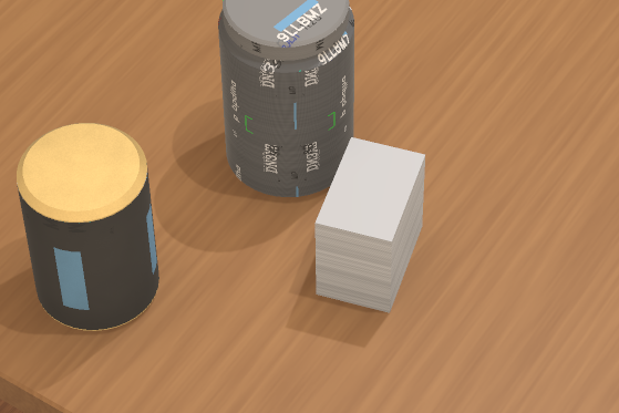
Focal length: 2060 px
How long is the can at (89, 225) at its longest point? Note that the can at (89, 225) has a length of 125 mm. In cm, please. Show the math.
Actual size ≈ 12.5 cm (your figure)
No estimate is needed, so the answer is 12.5 cm.
